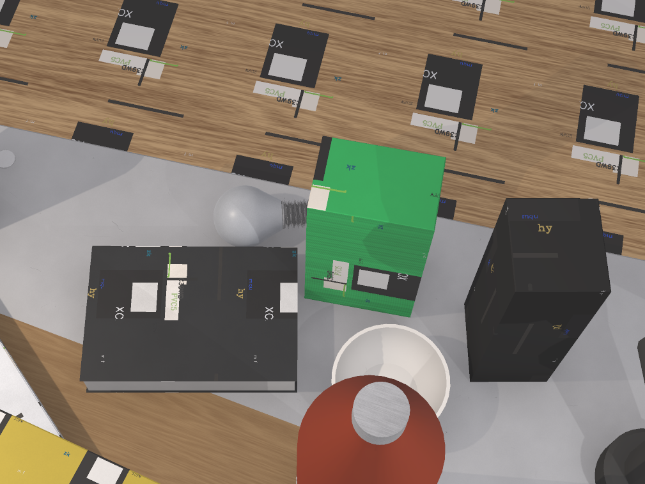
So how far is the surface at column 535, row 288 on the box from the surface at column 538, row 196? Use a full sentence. The segment joining the surface at column 535, row 288 on the box and the surface at column 538, row 196 has a length of 1.033 m.
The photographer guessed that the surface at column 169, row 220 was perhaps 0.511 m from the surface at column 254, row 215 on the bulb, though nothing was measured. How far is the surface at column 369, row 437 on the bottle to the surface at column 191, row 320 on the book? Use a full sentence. Going straight from the surface at column 369, row 437 on the bottle to the surface at column 191, row 320 on the book covers 0.345 m.
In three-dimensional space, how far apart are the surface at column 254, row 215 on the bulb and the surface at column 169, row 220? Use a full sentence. The vector from the surface at column 254, row 215 on the bulb to the surface at column 169, row 220 has a length of 0.095 m.
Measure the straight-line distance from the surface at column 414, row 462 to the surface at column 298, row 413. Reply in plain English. Straight-line distance, the surface at column 414, row 462 to the surface at column 298, row 413: 0.29 m.
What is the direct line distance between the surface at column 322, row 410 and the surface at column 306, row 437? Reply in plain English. Straight-line distance, the surface at column 322, row 410 to the surface at column 306, row 437: 0.019 m.
